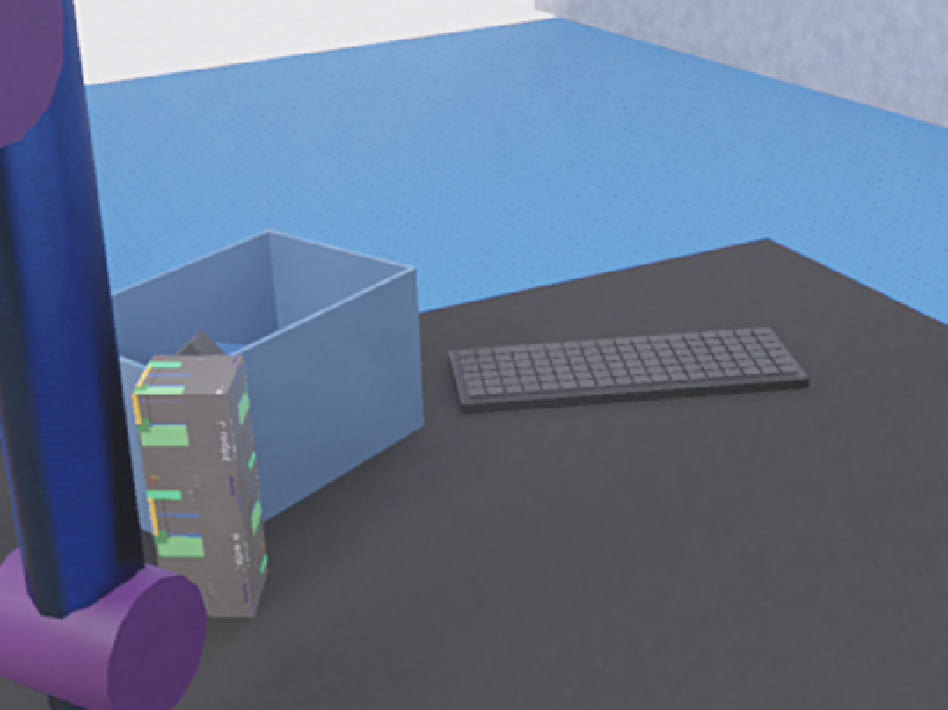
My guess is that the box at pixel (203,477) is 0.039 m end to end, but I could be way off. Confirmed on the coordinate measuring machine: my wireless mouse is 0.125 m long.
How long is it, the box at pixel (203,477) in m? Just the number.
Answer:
0.213
